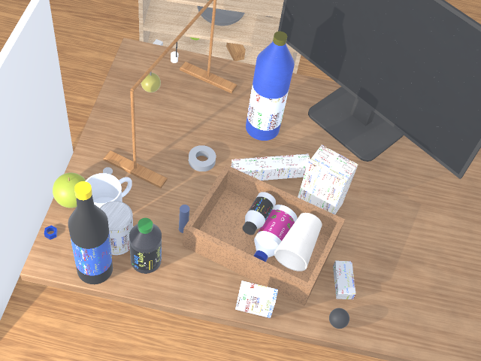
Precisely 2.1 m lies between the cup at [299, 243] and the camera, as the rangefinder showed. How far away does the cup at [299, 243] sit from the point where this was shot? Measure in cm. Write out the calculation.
Depth ≈ 210.0 cm, as given
Answer: 210.0 cm
